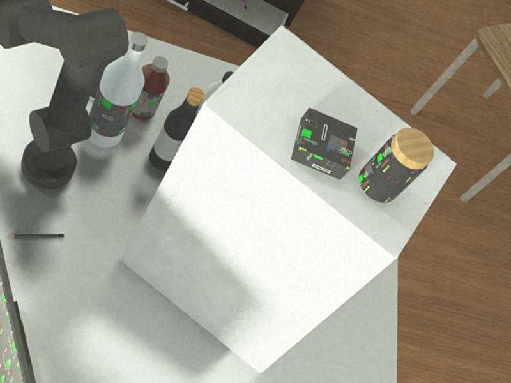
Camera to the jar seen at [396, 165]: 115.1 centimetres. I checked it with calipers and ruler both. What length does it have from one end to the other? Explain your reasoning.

Depth ≈ 115.1 cm (your figure)
Edge pixels: (367, 194), (425, 135)
Span in pixels = √((425 - 367)² + (194 - 135)²) = 83 px
Focal length ≈ 850 px
Actual span = depth × span in pixels / focal length = 115.1 × 83 / 850 = 11.2 cm
